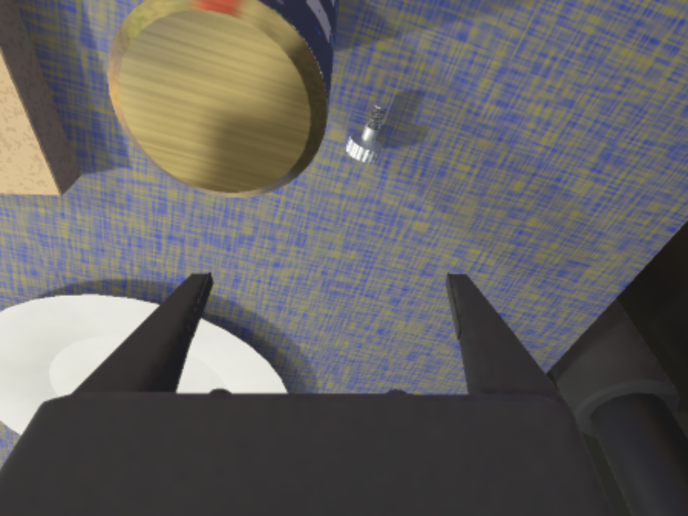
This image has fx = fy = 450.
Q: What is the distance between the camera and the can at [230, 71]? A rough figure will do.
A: 10 centimetres.
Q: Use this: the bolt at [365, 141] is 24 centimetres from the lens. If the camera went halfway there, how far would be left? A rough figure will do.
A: 12 centimetres.
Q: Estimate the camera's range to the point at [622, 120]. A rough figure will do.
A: 24 centimetres.
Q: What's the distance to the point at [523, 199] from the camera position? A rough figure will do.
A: 28 centimetres.
